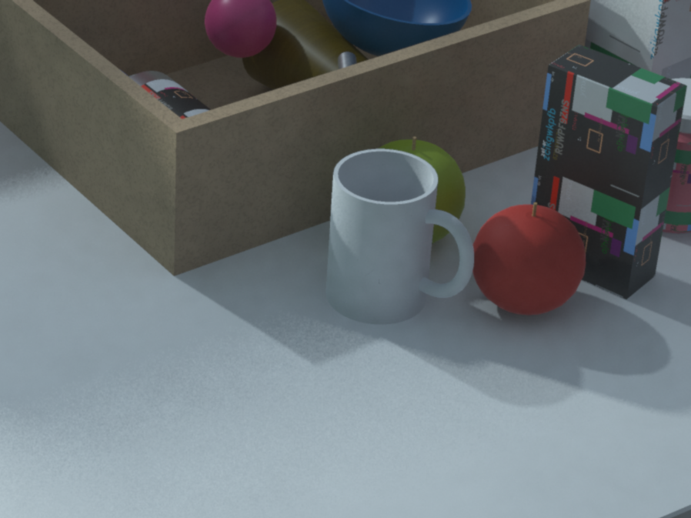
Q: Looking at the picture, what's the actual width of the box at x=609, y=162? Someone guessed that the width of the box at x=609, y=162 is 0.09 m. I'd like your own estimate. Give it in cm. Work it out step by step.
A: Depth ≈ 153.1 cm
Endpoints: (536, 160), (670, 183)
Apparent size = √((670 - 536)² + (183 - 160)²) = 136 px
Focal length ≈ 2170 px
True size = depth · apparent size / focal length = 153.1 · 136 / 2170 = 9.6 cm
